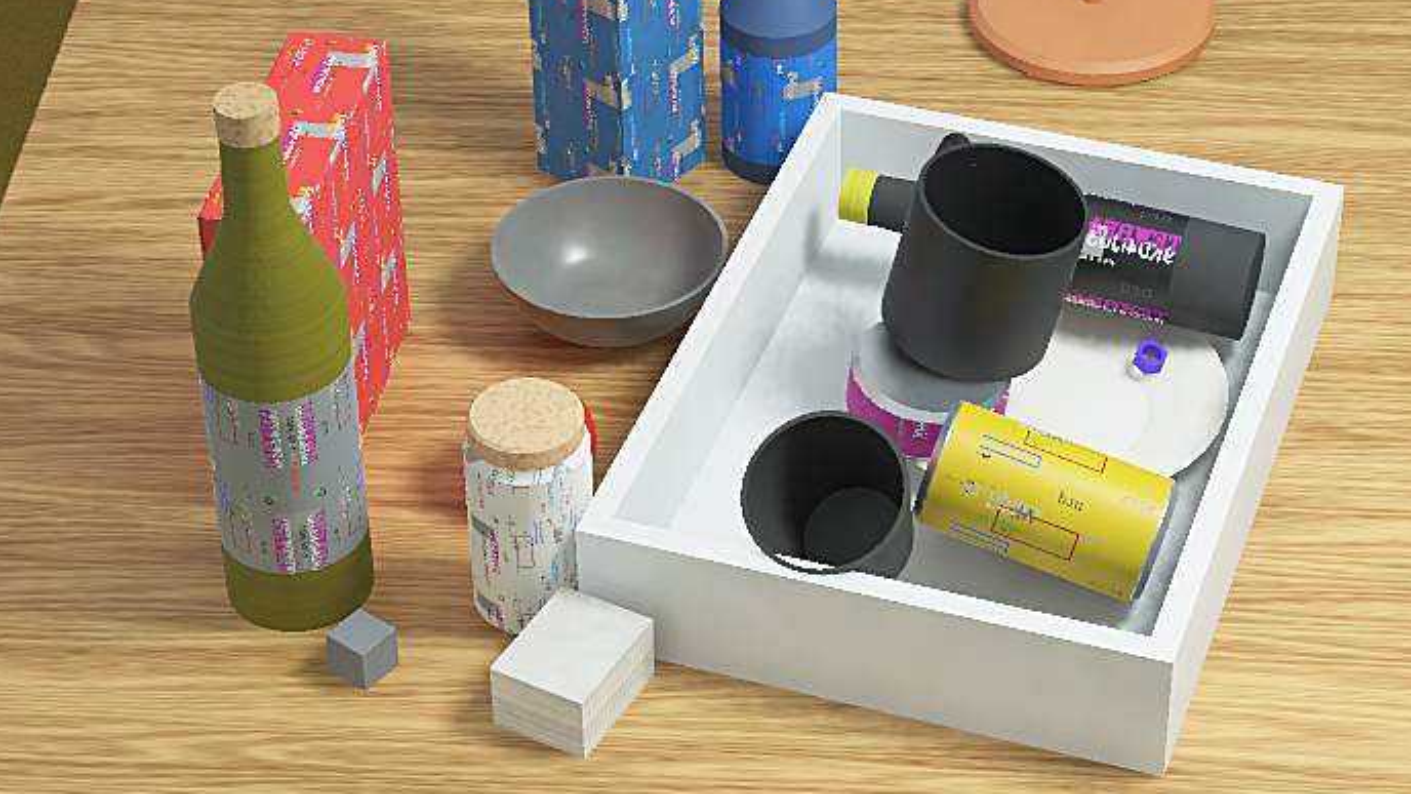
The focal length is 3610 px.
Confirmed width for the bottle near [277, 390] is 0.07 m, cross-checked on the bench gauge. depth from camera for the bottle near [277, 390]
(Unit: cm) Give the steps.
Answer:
Real size = 7.0 cm (your figure)
Opposite edges: (198, 365), (350, 348)
Size in pixels = √((350 − 198)² + (365 − 348)²) = 153 px
Depth = focal length × real size / size in pixels = 3610 × 7.0 / 153 = 165.2 cm
